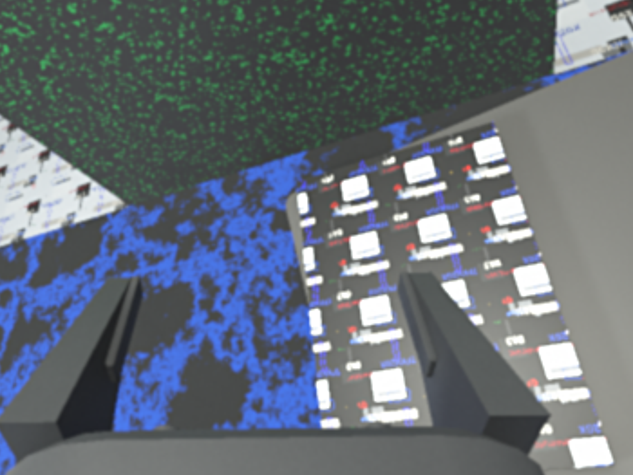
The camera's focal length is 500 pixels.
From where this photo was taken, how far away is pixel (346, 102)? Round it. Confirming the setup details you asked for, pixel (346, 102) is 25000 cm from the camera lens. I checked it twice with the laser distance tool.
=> Roughly 93 cm. The 25000 cm figure must have the wrong number or unit.
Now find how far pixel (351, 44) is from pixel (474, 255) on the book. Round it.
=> roughly 55 cm
